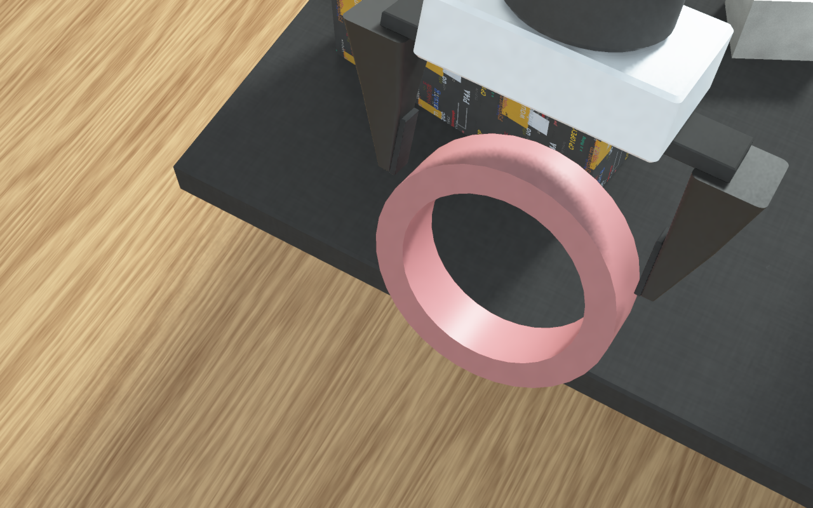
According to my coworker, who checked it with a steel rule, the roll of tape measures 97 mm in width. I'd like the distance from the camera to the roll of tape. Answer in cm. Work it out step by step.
Actual size = 9.7 cm (your figure)
Endpoints: (400, 184), (617, 333)
Size in the image = √((617 − 400)² + (333 − 184)²) = 263 px
Focal length ≈ 1100 px
Distance from the camera = focal length × actual size / size in the image = 1100 × 9.7 / 263 = 40.6 cm
